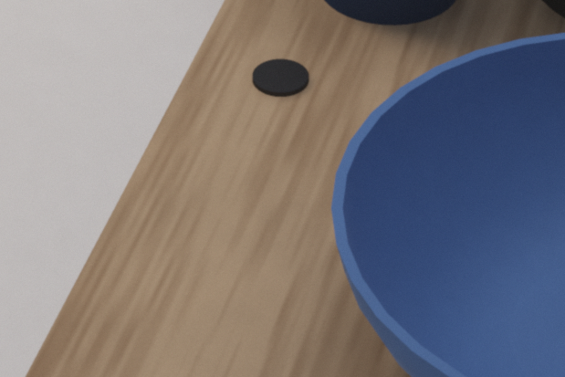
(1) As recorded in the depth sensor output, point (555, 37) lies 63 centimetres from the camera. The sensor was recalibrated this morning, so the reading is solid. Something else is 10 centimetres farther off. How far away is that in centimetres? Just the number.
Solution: 73
